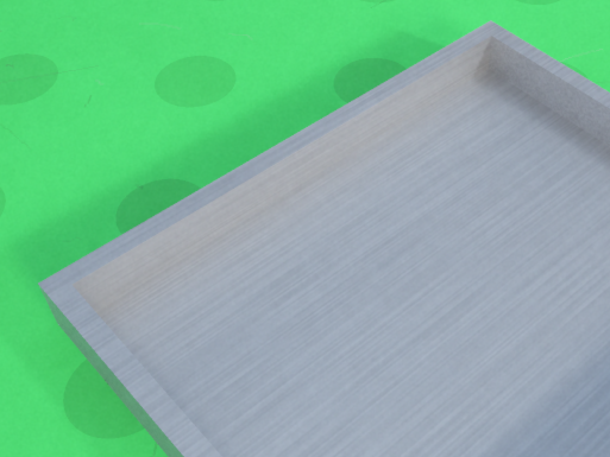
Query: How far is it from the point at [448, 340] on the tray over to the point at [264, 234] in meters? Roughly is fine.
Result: about 0.05 m
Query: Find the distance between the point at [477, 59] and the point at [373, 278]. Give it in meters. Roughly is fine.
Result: about 0.08 m
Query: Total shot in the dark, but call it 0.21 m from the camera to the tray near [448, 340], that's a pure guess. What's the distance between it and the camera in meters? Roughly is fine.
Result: about 0.19 m
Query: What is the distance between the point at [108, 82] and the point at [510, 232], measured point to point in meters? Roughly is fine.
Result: about 0.12 m
